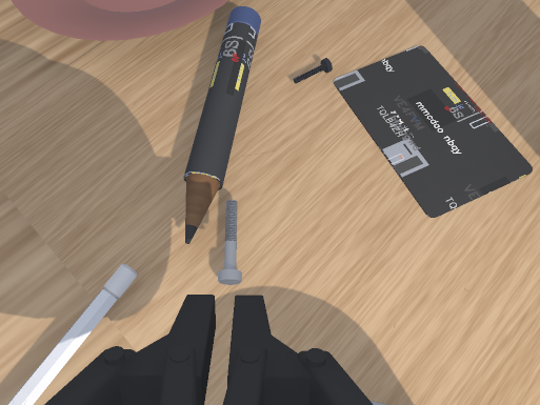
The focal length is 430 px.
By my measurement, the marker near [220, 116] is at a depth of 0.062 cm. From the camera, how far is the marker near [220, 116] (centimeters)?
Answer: I think there's been a mix-up: it looks like 19 cm, not 0.062 cm.
